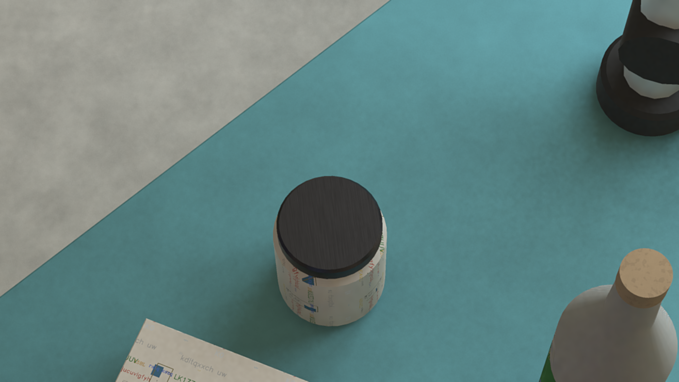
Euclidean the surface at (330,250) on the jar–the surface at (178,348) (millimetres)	133
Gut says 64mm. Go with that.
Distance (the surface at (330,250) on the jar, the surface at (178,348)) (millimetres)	133
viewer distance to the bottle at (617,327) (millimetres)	965
